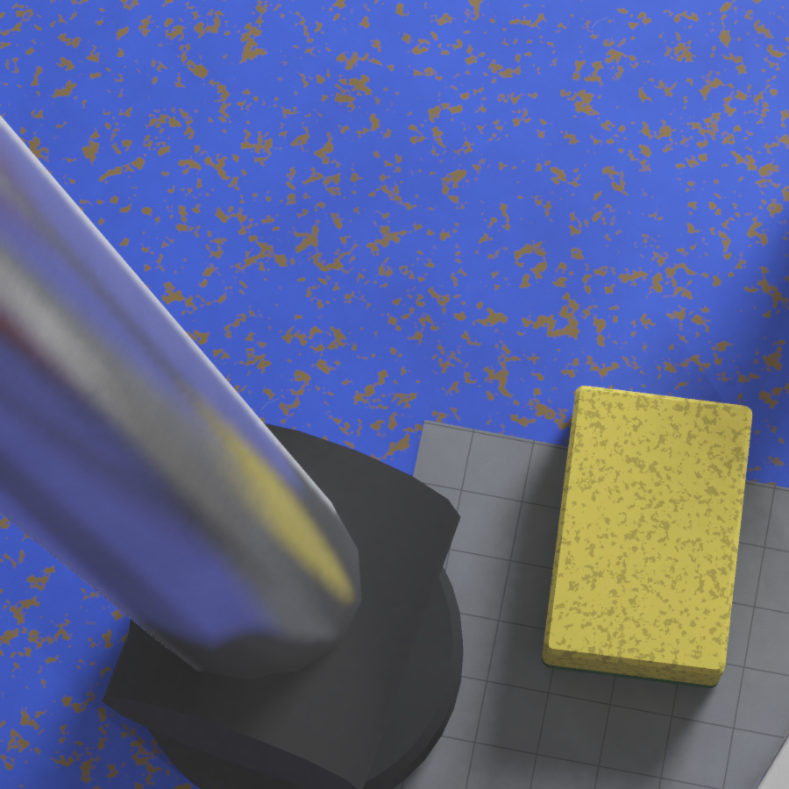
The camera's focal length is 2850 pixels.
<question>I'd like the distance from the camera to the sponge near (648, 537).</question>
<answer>46 inches</answer>
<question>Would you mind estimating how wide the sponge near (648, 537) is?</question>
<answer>2.9 inches</answer>
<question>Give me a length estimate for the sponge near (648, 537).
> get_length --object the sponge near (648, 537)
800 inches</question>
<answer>I think there's been a mix-up: it looks like 4.6 inches, not 800 inches.</answer>
